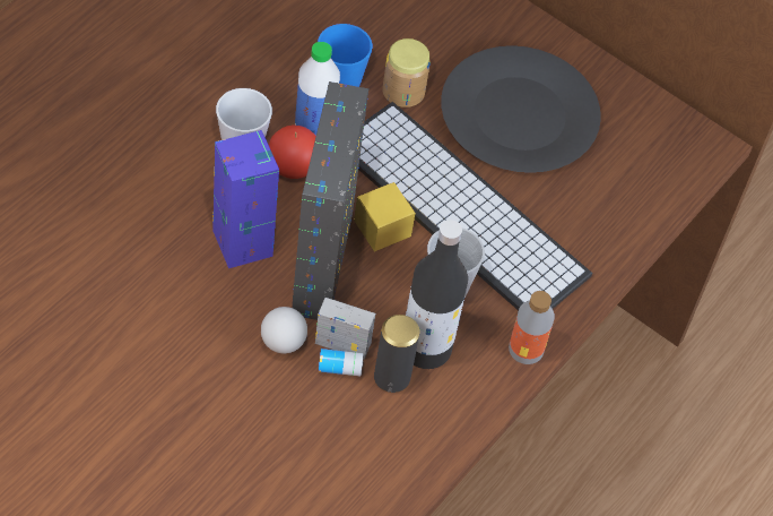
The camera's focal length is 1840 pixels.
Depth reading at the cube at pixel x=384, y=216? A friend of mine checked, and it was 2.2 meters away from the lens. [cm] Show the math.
Depth ~ 220.0 cm, as given
There's nothing to calculate: the depth is 220.0 cm.
